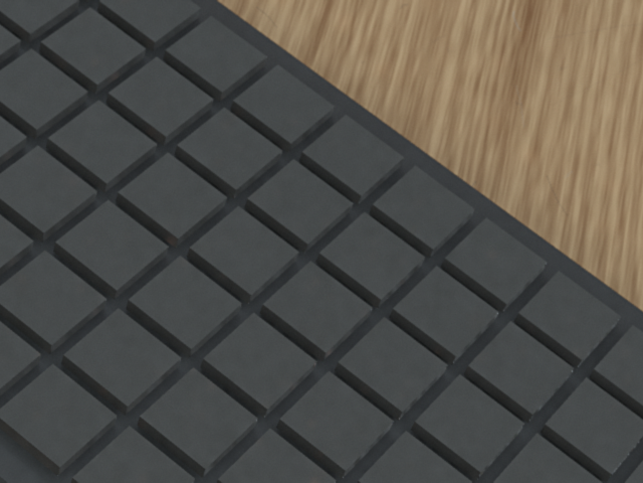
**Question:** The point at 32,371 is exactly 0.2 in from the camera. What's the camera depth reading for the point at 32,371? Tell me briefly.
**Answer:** 0.2 in can't be right. It looks like about 15.1 in.

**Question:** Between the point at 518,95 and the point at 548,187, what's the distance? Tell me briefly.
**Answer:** About 1.1 in, straight-line.

